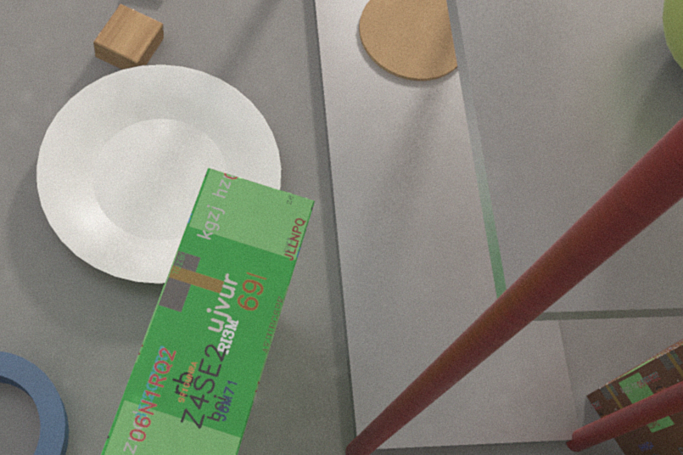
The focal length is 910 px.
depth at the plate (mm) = 704
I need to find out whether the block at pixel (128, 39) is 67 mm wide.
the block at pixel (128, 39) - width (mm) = 44
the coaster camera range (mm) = 767
